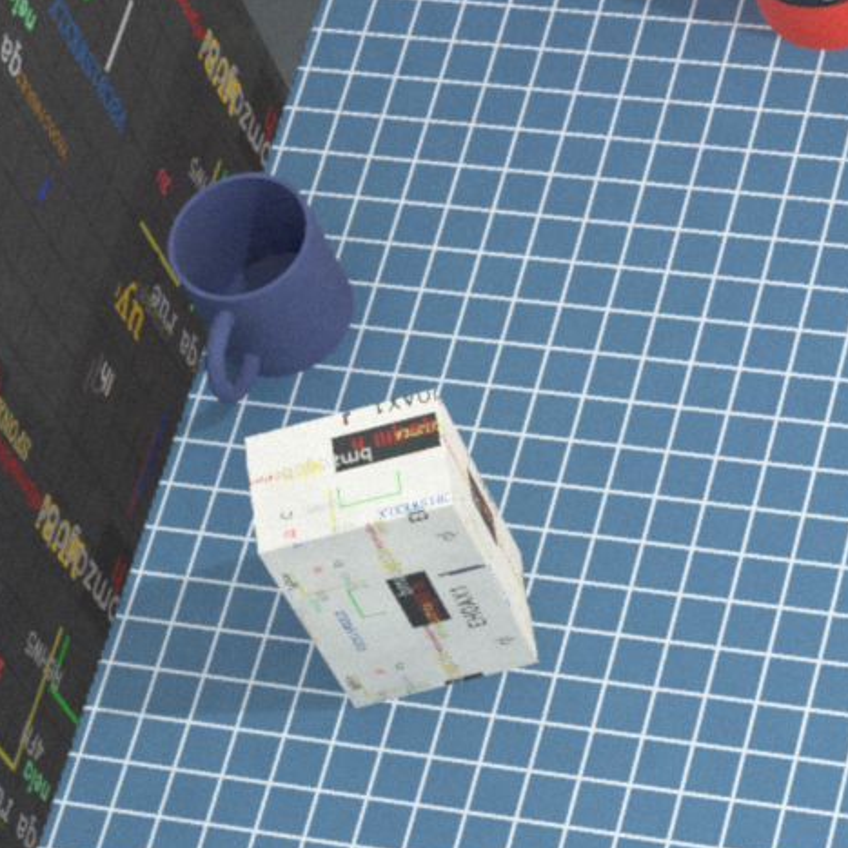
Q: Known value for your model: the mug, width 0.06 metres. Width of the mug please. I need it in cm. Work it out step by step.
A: Actual size ~ 6.0 cm (as stated)
So the width is 6.0 cm.
